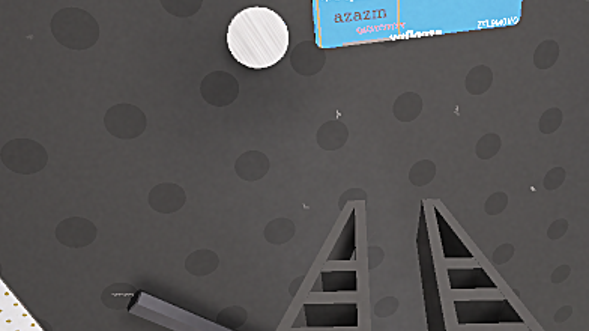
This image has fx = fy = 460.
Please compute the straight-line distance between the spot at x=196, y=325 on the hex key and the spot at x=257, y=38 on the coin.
about 121 mm
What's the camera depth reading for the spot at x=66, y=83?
about 158 mm
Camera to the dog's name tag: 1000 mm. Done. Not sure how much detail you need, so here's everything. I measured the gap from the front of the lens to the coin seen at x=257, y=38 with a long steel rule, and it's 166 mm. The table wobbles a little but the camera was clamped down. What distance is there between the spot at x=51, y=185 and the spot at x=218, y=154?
about 59 mm
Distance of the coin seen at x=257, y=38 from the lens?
166 mm
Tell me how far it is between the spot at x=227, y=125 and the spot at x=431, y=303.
about 107 mm
